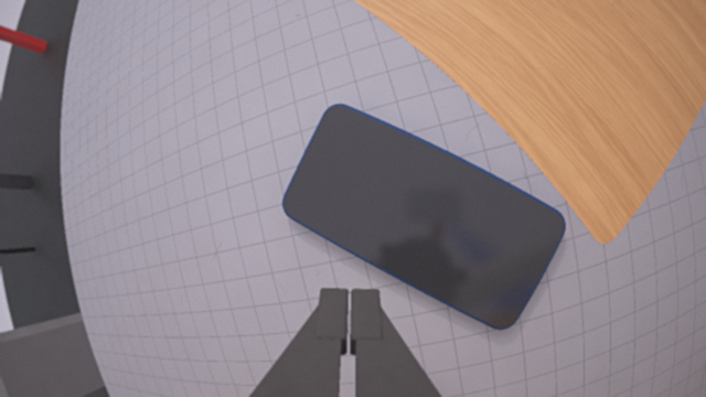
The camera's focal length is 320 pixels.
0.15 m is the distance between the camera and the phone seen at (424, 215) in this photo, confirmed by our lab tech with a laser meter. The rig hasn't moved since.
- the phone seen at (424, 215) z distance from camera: 0.15 m
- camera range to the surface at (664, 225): 0.122 m
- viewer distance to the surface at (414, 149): 0.152 m
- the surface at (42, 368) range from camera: 0.582 m
